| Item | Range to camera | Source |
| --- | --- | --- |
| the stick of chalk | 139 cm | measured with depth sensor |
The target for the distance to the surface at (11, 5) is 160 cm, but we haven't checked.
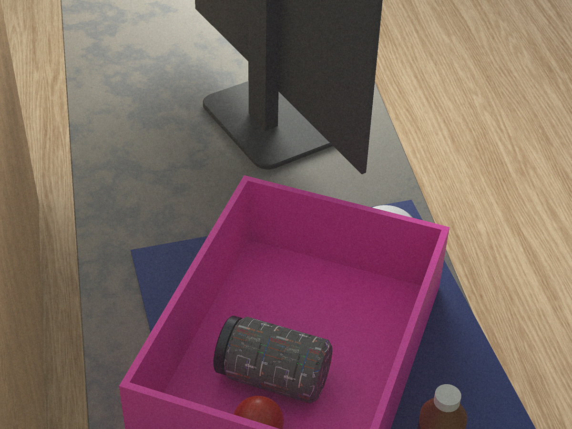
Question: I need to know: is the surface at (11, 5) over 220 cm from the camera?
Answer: yep

